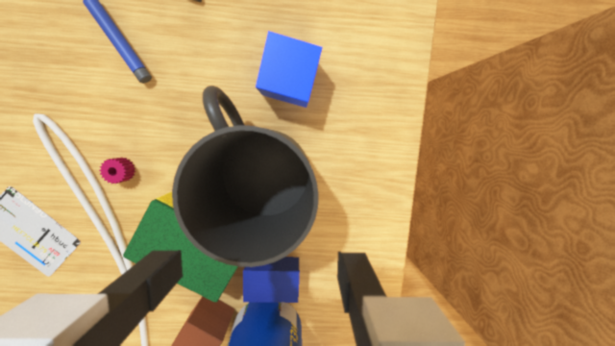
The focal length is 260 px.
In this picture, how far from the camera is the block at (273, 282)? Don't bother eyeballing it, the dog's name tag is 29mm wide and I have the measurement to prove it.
250mm
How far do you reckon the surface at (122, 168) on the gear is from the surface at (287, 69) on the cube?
180mm
